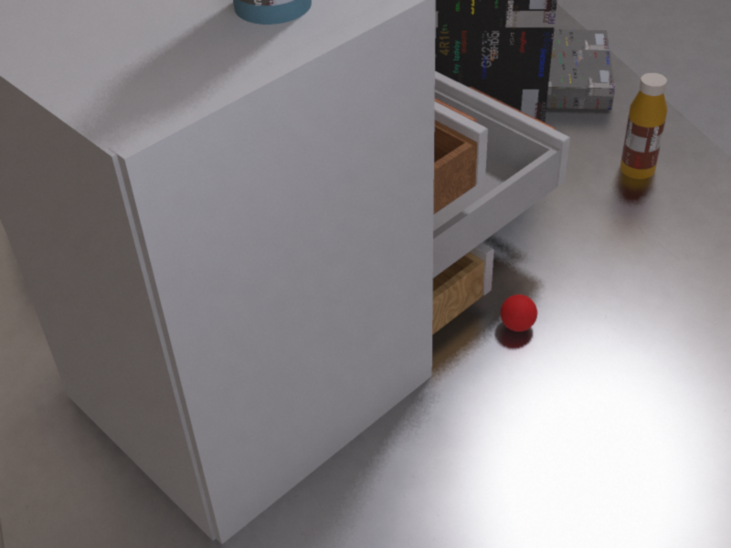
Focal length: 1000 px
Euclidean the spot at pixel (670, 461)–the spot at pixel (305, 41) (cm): 53.8
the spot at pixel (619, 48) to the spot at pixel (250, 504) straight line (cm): 260.8
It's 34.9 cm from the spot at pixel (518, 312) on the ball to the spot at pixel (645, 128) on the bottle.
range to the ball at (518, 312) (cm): 113.7
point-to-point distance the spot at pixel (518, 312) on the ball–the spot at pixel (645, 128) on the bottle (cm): 34.9
